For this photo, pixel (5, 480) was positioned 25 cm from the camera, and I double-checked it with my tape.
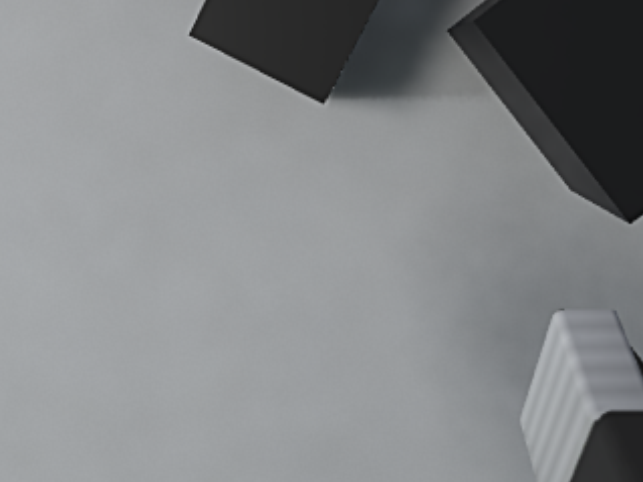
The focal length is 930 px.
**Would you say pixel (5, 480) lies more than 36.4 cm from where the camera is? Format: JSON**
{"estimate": false}

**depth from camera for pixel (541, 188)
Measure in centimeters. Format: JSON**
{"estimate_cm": 23.1}

